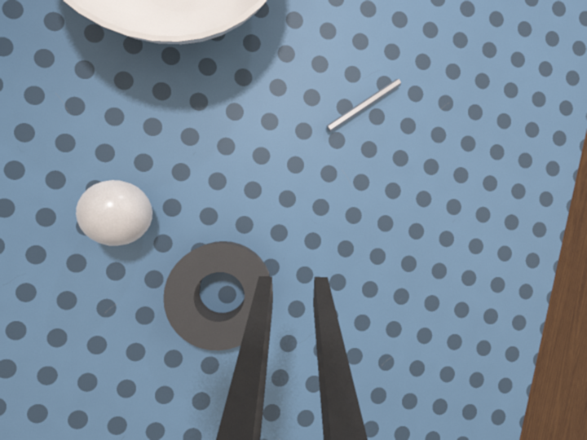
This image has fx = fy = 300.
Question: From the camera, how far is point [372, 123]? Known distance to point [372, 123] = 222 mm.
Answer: 222 mm

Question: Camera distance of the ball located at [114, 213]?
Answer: Approx. 165 mm

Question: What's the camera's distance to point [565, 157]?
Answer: Approx. 241 mm

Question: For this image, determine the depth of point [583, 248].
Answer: Approx. 1138 mm

